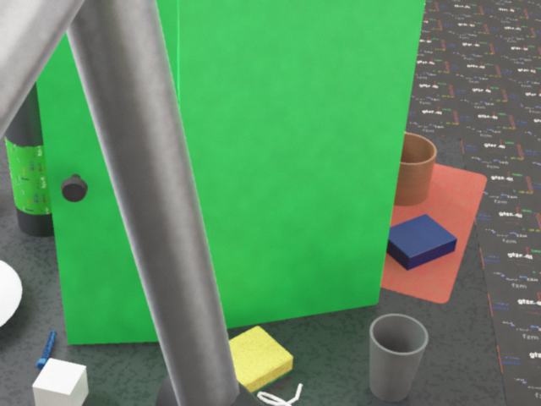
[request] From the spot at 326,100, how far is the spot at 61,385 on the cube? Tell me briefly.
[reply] Around 424 mm.
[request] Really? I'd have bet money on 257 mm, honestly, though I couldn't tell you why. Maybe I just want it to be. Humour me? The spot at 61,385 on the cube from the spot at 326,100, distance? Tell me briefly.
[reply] Around 424 mm, point to point.
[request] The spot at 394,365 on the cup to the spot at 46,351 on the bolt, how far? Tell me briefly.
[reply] The distance is about 410 mm.
